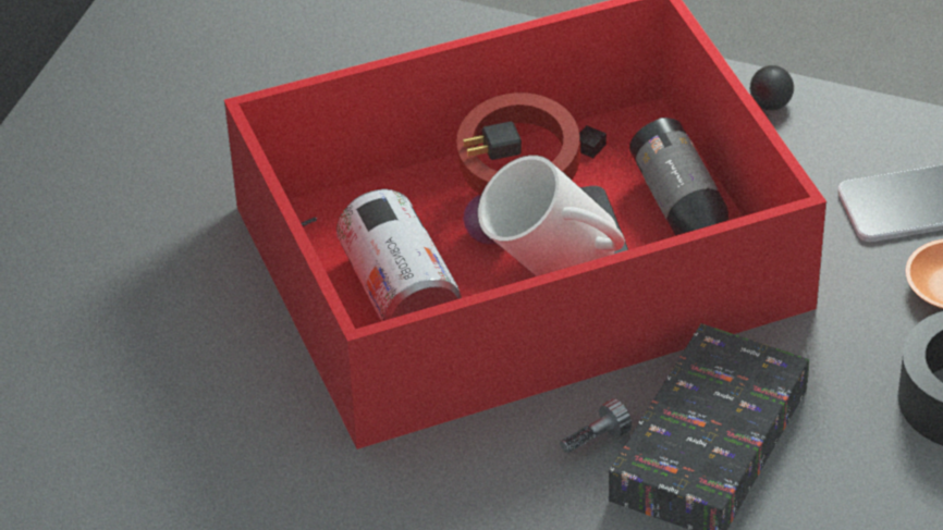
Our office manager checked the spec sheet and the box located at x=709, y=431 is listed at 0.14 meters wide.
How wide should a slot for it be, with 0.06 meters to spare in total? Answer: 0.2 meters
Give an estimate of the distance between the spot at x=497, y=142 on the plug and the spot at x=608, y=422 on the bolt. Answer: 0.39 meters
